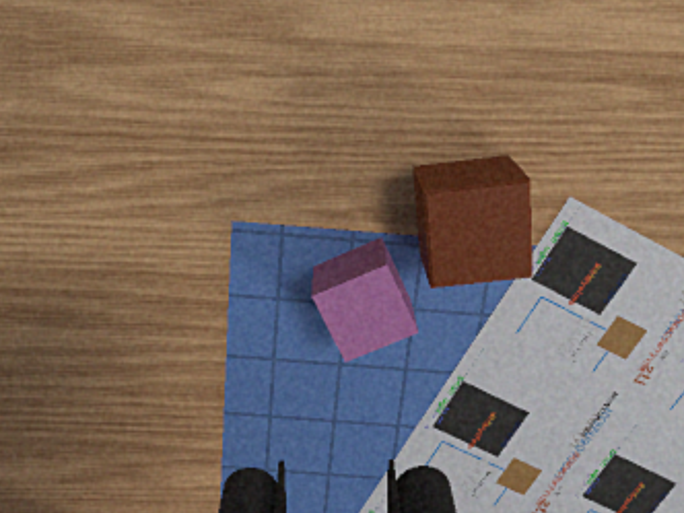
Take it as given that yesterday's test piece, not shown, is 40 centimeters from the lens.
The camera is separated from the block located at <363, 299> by 26.3 centimeters.
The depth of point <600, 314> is 29.7 centimeters.
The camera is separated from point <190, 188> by 27.7 centimeters.
